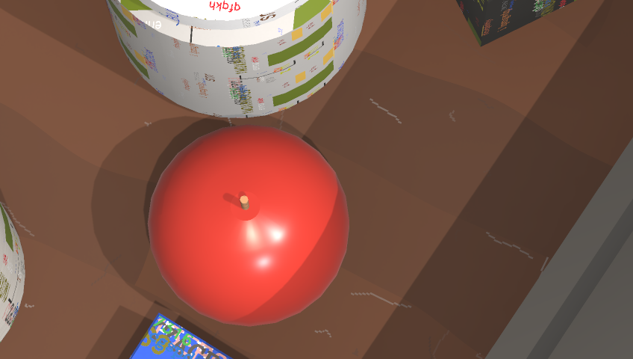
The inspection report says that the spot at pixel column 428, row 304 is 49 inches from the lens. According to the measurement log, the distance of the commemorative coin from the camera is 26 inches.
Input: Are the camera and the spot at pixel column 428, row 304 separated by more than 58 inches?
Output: No.
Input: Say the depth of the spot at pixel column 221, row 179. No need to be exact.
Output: 46 inches.
